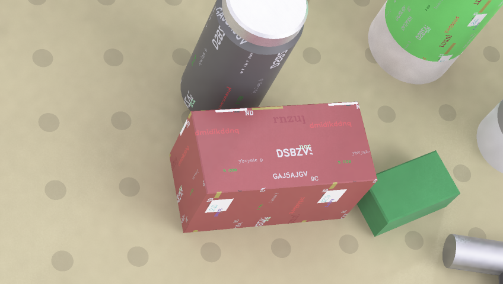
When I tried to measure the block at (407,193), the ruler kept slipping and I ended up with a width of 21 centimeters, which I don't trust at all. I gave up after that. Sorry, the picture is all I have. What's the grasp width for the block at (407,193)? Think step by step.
Depth ~ 95.5 cm
Opposite edges: (395, 166), (416, 218)
Span in pixels = sqrt((416 - 395)**2 + (218 - 166)**2) = 56 px
Focal length ~ 1220 px
True span = depth * span in pixels / focal length = 95.5 * 56 / 1220 = 4.4 cm
